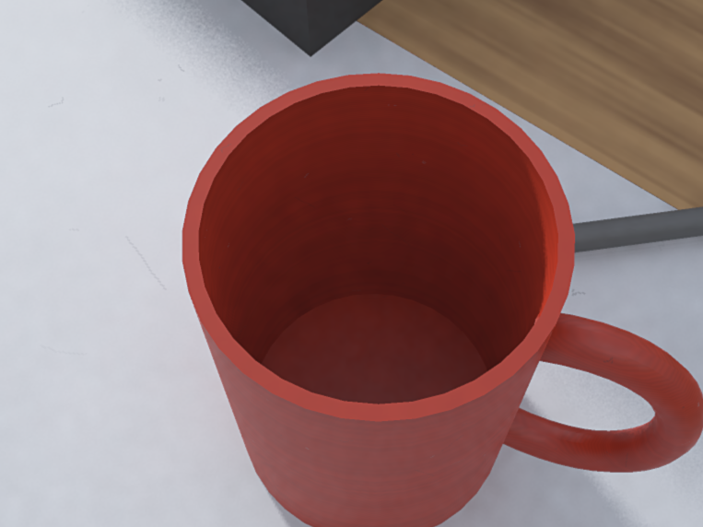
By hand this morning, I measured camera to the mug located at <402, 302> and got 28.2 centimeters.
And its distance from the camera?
28.2 centimeters

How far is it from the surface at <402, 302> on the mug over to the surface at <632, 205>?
7.7 centimeters

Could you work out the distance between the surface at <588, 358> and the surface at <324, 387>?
10 centimeters

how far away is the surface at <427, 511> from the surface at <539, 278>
6.8 centimeters

